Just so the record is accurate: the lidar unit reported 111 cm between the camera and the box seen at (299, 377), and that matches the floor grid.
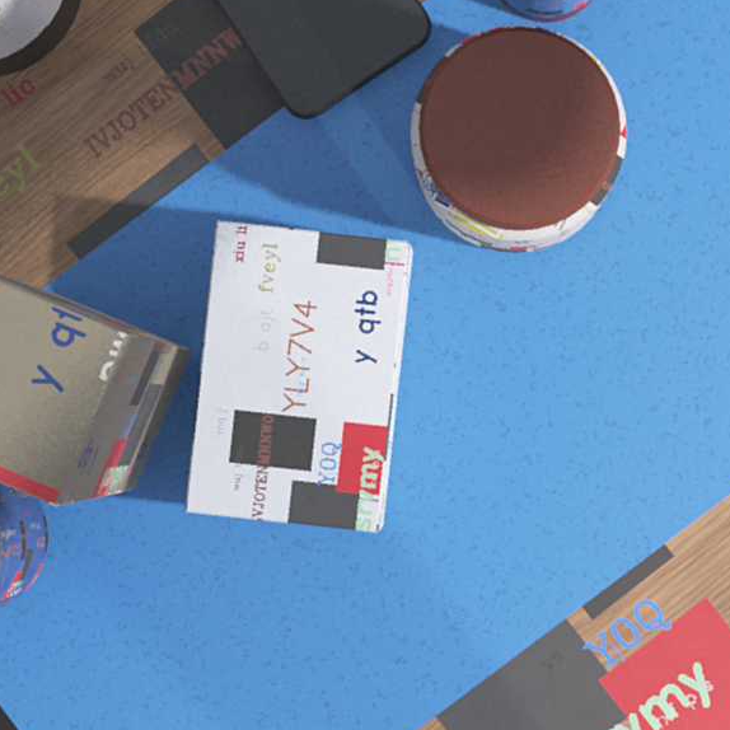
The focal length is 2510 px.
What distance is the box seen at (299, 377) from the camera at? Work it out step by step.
Depth = 111.0 cm (your figure)
So the depth is 111.0 cm.
